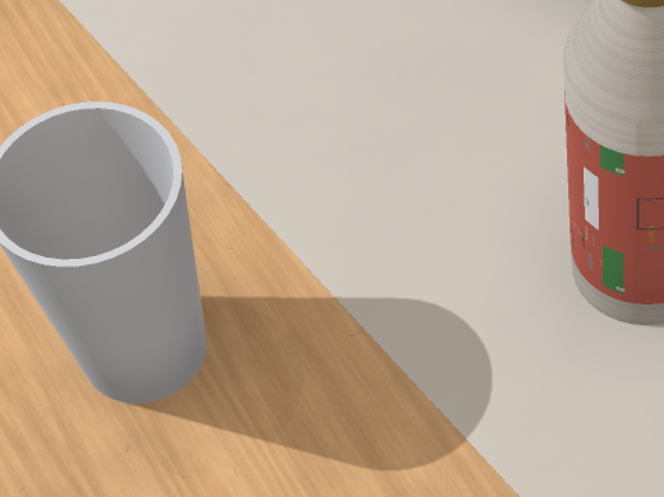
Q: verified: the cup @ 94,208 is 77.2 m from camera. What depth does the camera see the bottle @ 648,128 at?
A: approx. 68.2 cm
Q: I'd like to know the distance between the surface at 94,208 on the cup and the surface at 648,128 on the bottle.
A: approx. 21.6 cm
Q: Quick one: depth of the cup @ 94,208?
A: I think there's been a mix-up: it looks like 77.2 cm, not 77.2 m.
